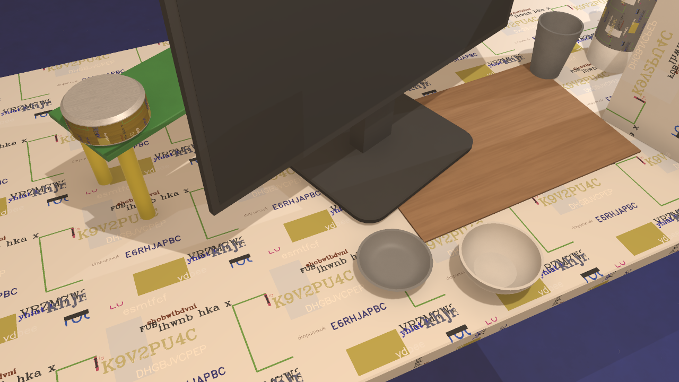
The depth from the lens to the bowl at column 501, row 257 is 25.3 inches.
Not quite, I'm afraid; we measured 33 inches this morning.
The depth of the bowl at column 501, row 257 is 33 inches.
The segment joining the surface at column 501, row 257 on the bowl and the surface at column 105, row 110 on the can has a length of 23.4 inches.
